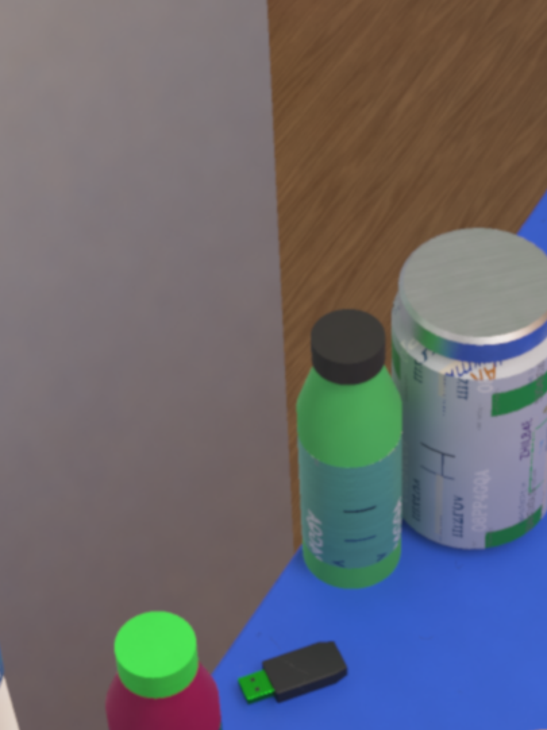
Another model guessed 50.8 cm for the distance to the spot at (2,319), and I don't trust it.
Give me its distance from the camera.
around 147.2 cm
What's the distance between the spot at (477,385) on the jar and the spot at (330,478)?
around 7.4 cm
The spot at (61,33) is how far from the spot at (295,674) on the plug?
around 52.8 cm
